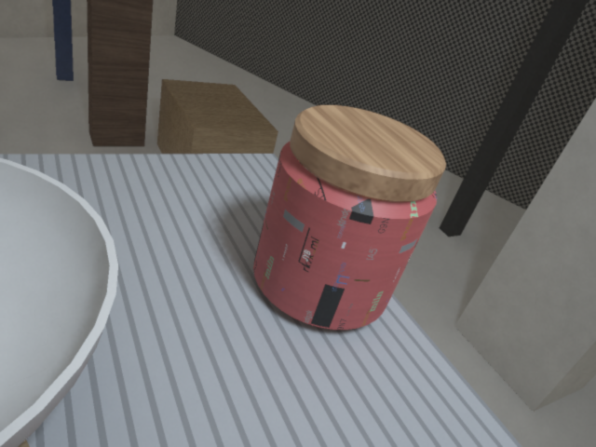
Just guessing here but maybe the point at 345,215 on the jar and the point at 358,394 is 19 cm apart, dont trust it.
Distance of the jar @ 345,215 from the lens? roughly 19.3 cm
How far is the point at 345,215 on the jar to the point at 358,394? roughly 8.4 cm
